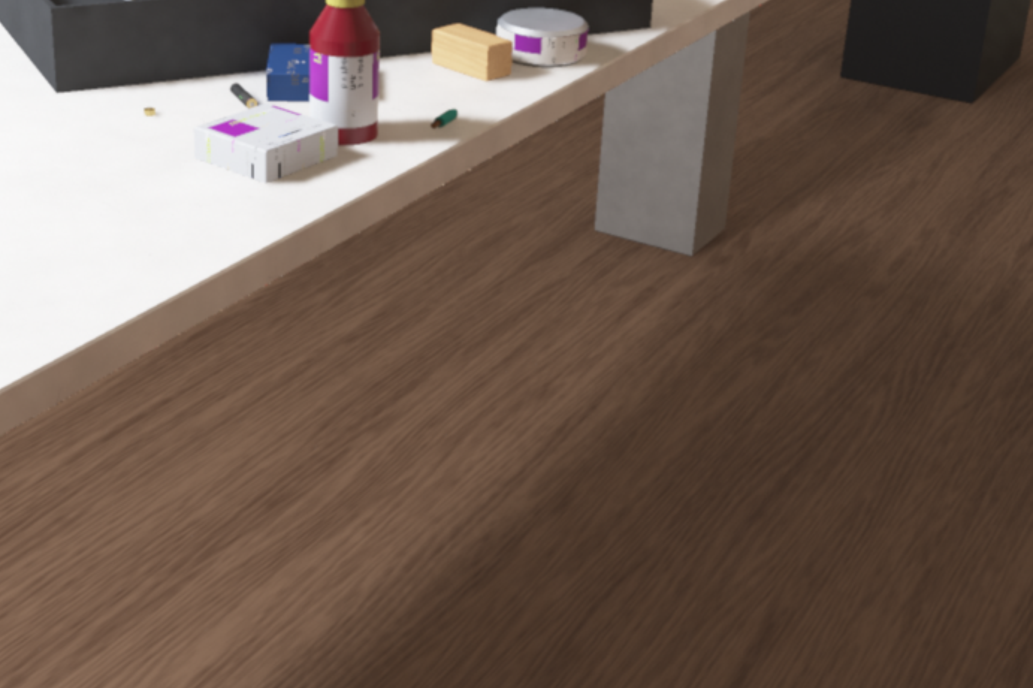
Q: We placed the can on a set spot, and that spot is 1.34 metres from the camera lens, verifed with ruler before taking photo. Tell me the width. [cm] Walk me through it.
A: Depth ≈ 134.0 cm, as given
Edge pixels: (504, 38), (586, 38)
Size in pixels = 586 − 504 = 82 px
Focal length ≈ 1610 px
Physical size = depth × size in pixels / focal length = 134.0 × 82 / 1610 = 6.8 cm
